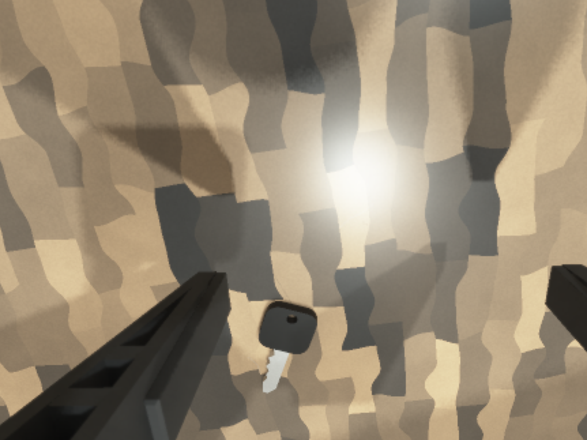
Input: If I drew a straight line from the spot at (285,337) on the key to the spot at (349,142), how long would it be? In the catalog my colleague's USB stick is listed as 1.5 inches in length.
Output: 3 inches
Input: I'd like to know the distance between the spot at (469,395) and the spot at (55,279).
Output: 6.5 inches
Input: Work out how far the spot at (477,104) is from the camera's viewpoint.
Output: 4.1 inches
